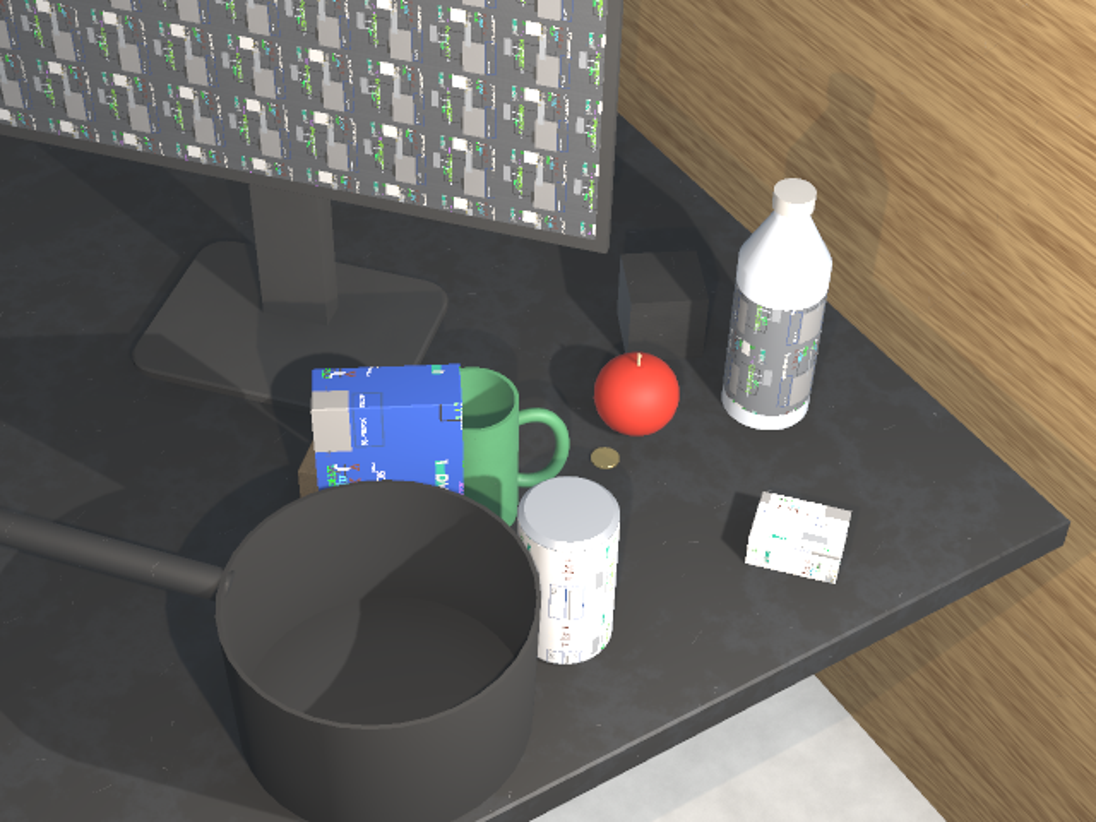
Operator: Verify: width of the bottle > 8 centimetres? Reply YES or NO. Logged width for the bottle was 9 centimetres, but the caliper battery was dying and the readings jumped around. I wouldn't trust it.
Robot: NO.
